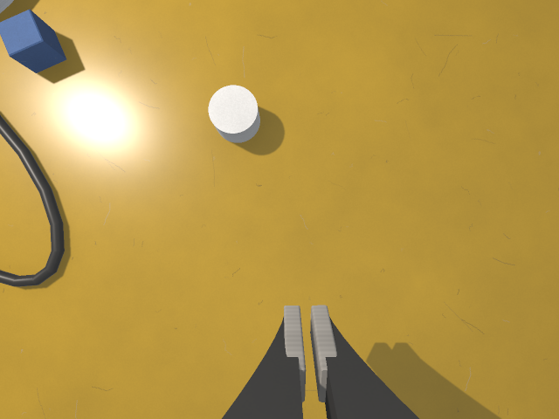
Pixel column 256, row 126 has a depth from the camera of 185 mm.
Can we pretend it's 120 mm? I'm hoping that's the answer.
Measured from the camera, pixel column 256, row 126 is 185 mm away.
